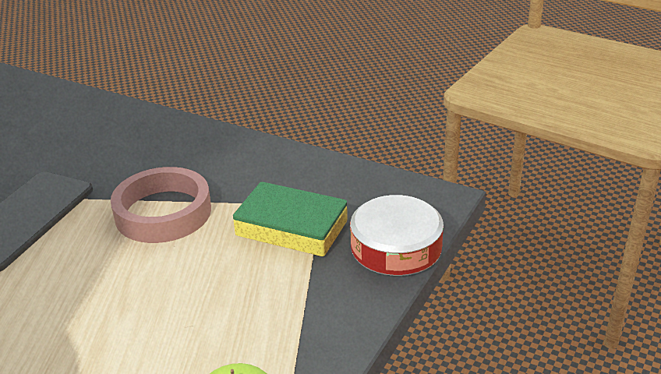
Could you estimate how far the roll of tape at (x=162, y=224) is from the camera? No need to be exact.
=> The camera is 0.77 m from the roll of tape at (x=162, y=224).
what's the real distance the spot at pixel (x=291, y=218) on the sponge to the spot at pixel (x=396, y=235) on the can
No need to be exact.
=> Looks like 0.1 m.
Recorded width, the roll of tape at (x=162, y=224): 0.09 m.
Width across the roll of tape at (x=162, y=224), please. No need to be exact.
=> 0.09 m, as you mentioned.
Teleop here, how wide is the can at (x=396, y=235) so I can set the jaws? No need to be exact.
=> 0.08 m wide.
